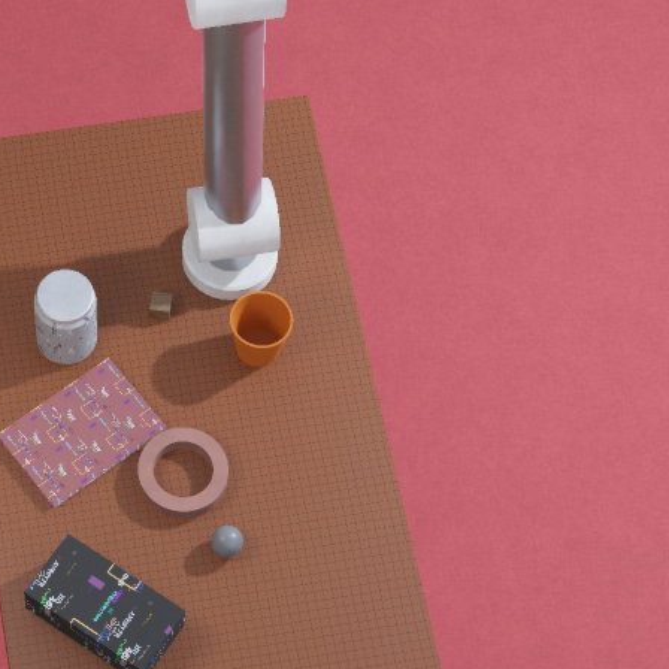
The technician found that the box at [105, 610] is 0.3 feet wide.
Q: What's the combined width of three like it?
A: 0.9 feet
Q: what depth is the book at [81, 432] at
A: 8.5 feet
